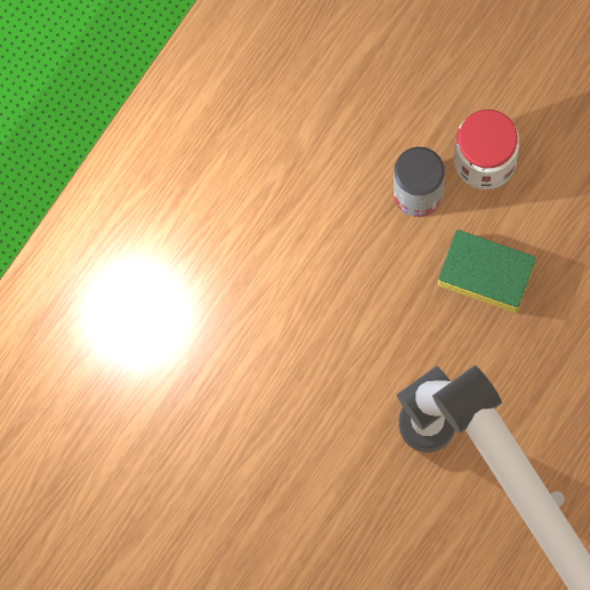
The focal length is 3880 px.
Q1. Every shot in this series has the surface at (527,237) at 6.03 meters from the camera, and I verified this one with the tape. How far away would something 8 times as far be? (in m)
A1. 48.24 meters

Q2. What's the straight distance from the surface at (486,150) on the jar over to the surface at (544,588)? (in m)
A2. 0.67 meters

